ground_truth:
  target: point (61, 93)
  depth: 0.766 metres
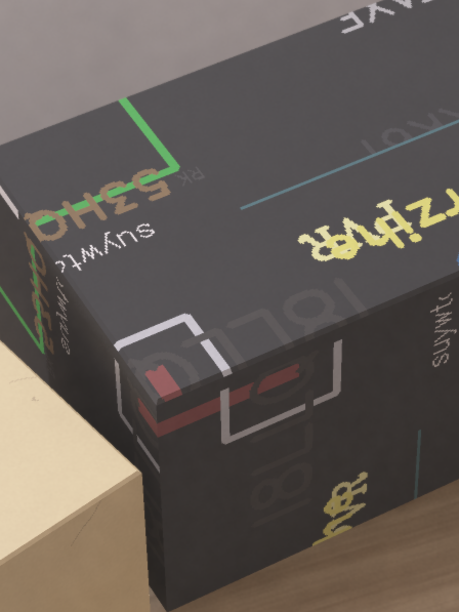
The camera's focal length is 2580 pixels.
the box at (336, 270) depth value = 0.374 metres
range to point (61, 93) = 0.766 metres
